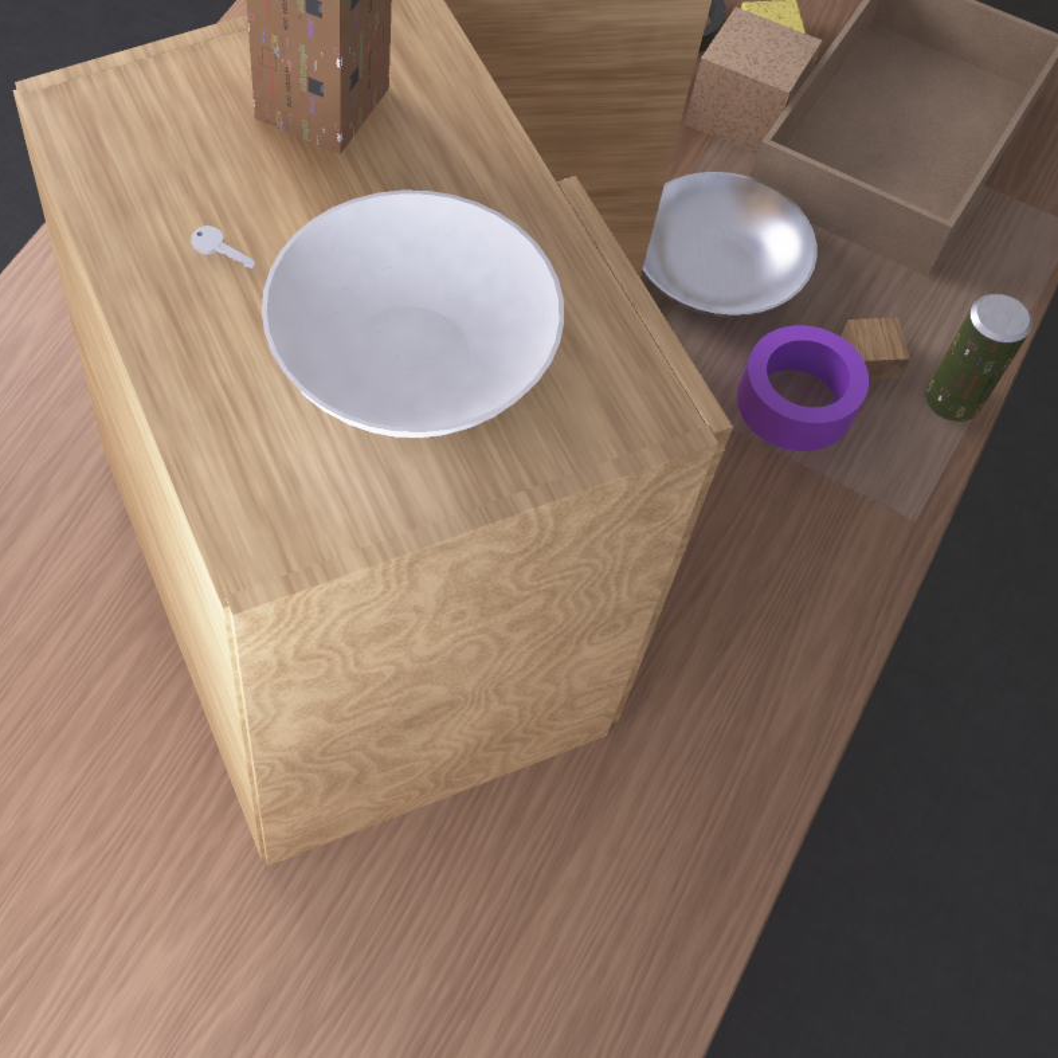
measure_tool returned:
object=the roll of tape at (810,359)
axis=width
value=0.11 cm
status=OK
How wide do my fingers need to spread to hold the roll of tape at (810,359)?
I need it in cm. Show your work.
0.11 cm can't be right, so I'll go by the picture.
Depth ≈ 145.1 cm
Endpoints: (748, 361), (855, 414)
Apparent size = √((855 - 748)² + (414 - 361)²) = 119 px
Focal length ≈ 1580 px
True size = depth · apparent size / focal length = 145.1 · 119 / 1580 = 10.9 cm
